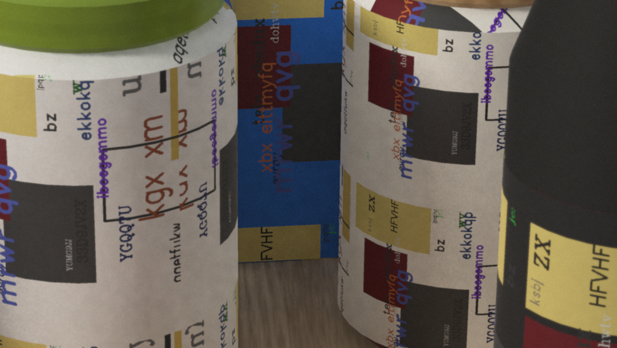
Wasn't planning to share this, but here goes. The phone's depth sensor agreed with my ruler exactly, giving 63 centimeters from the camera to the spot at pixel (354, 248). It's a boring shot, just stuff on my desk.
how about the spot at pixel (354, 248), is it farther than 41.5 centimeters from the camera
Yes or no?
Yes
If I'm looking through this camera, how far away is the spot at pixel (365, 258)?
62.5 centimeters
